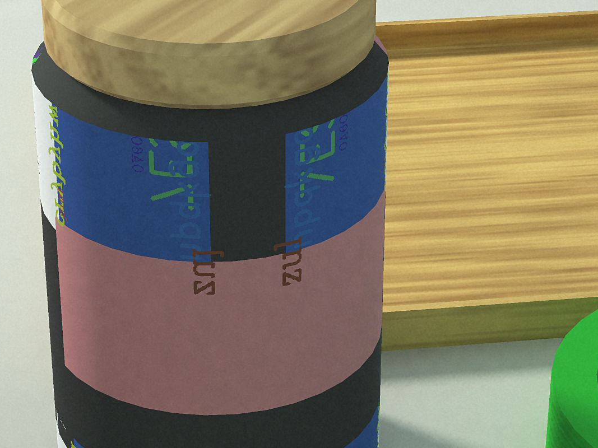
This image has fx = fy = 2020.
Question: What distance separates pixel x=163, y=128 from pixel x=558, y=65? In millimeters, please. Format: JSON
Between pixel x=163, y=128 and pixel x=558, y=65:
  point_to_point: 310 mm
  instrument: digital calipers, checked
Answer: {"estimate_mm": 310}

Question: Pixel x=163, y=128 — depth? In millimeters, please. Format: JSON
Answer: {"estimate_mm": 419}

